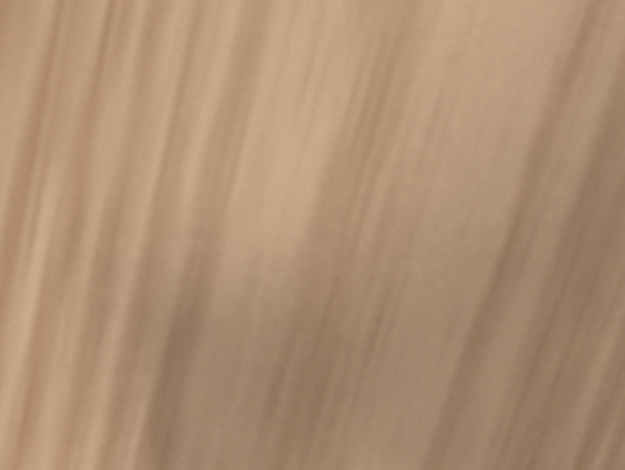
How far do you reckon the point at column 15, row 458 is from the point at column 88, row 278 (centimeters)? 3.4
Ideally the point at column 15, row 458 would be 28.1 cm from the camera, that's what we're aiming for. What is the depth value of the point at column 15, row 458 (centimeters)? 18.4
